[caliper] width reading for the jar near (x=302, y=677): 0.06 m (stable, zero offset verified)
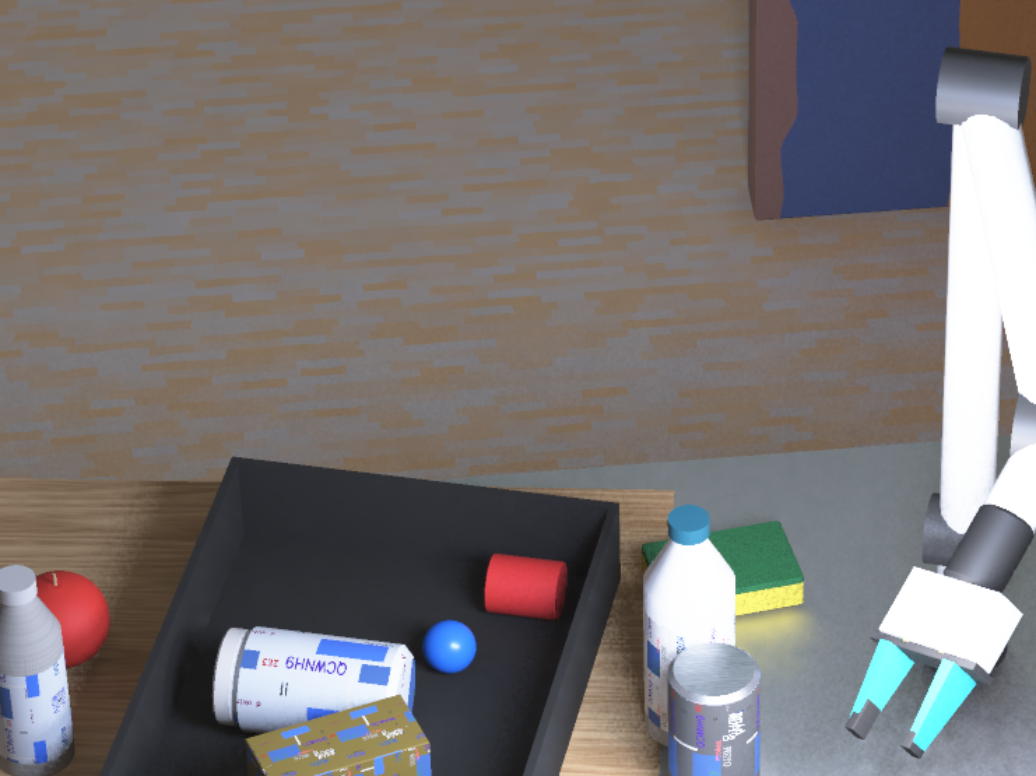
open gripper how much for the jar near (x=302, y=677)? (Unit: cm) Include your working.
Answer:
Real size ≈ 6.0 cm (given)
So the width is 6.0 cm.
